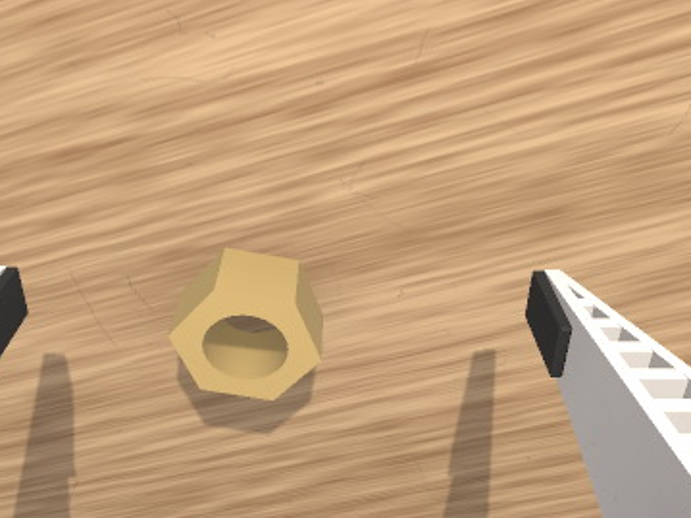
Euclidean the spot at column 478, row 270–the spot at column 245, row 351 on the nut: 0.06 m
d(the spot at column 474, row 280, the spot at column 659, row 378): 0.07 m
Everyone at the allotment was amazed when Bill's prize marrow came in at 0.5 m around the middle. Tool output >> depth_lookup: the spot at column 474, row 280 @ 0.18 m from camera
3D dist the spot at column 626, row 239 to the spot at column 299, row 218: 0.08 m
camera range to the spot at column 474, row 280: 0.18 m
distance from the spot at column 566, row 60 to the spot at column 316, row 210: 0.07 m
